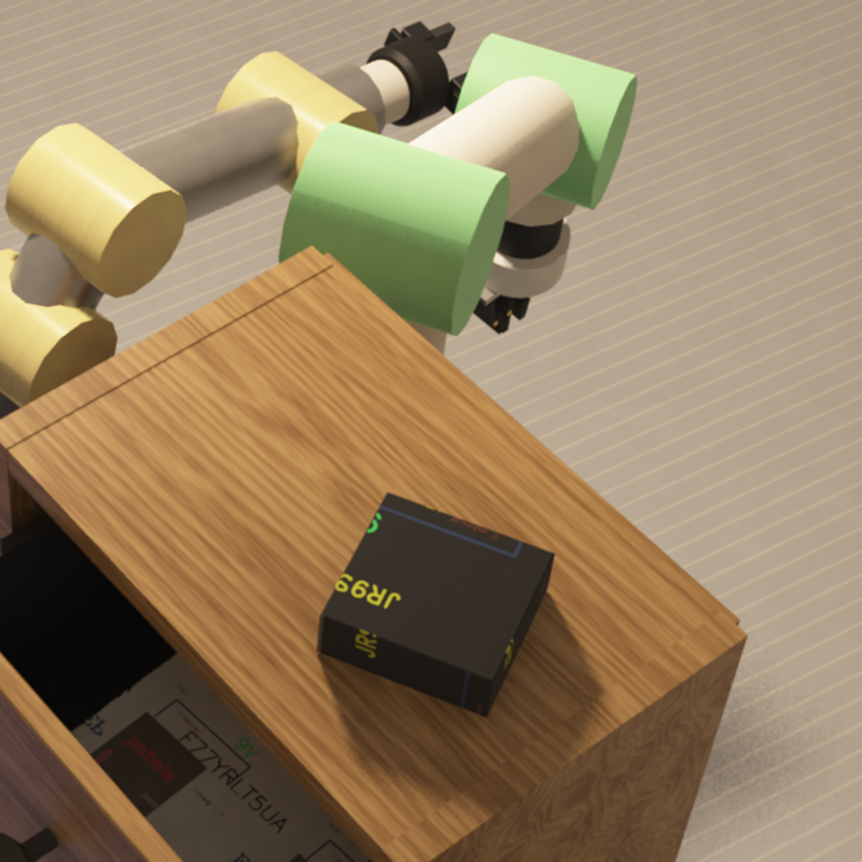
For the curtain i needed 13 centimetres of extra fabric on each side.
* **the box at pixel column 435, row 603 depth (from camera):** 101.1 centimetres
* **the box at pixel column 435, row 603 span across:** 8 centimetres
